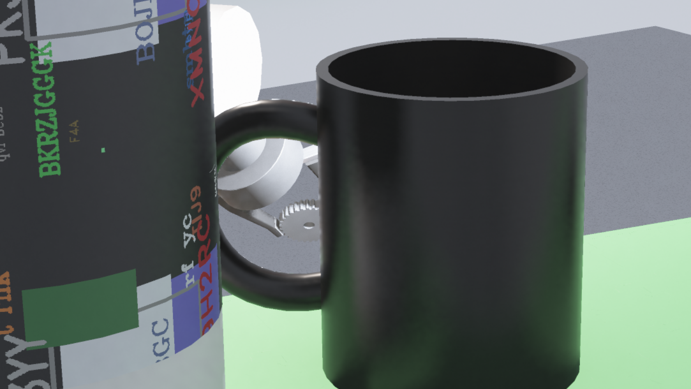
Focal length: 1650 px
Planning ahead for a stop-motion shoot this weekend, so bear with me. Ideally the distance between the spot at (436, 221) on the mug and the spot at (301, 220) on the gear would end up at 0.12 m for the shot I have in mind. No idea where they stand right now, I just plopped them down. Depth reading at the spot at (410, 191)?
Roughly 0.383 m from the viewpoint.
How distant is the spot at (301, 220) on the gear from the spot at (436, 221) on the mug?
It comes to 1.13 m.
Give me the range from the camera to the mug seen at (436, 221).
0.384 m, roughly.
